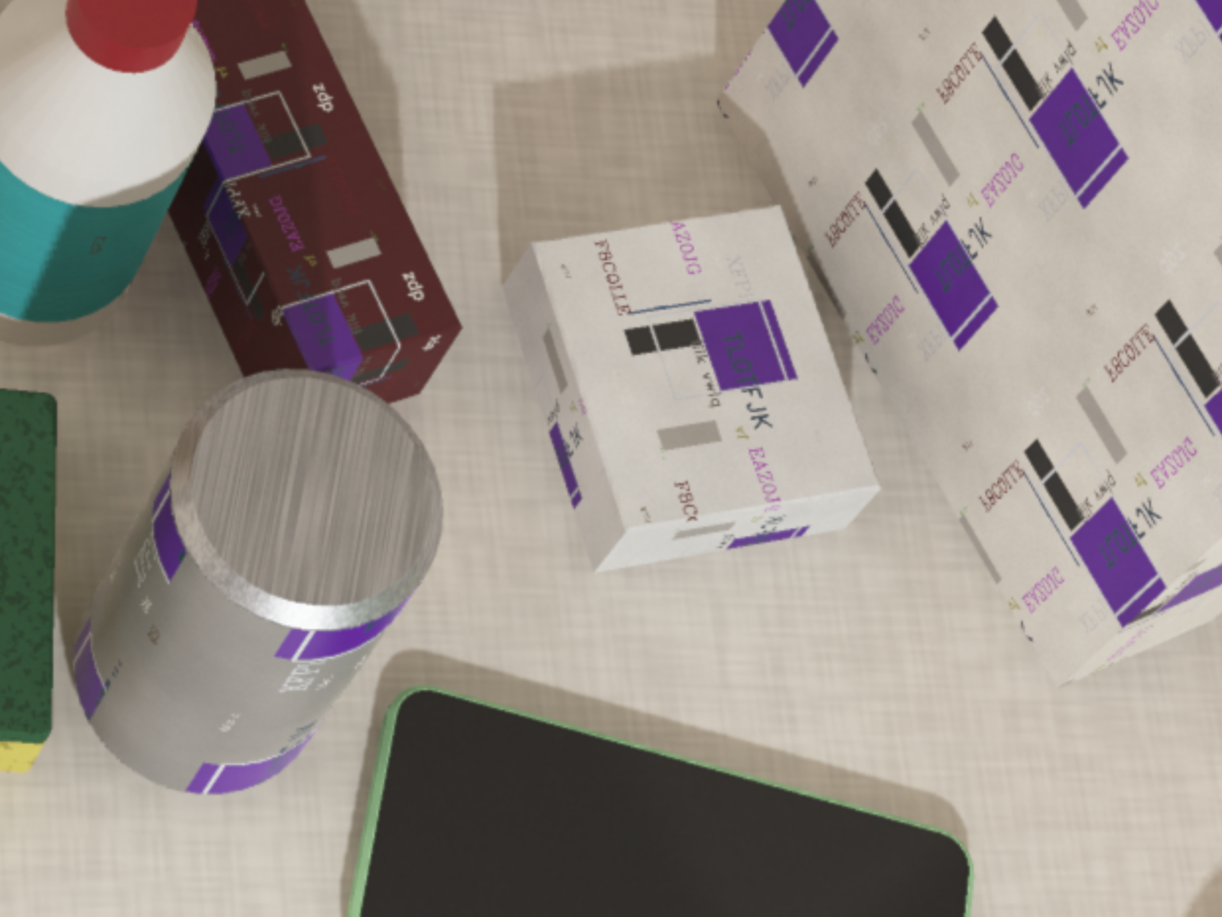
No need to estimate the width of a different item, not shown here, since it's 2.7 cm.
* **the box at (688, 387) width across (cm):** 8
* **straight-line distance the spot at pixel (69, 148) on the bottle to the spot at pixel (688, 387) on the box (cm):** 19.7
